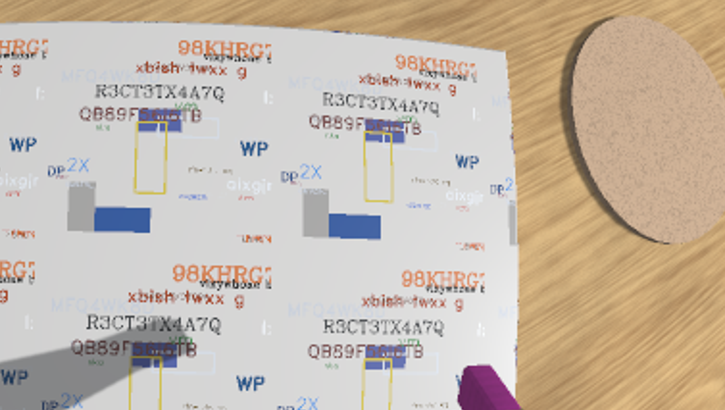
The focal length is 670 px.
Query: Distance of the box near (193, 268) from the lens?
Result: 164 mm
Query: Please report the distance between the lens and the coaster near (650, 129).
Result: 276 mm
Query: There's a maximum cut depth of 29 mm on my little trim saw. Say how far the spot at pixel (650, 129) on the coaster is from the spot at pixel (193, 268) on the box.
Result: 210 mm
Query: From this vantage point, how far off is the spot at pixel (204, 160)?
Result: 169 mm
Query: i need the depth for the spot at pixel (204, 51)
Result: 174 mm
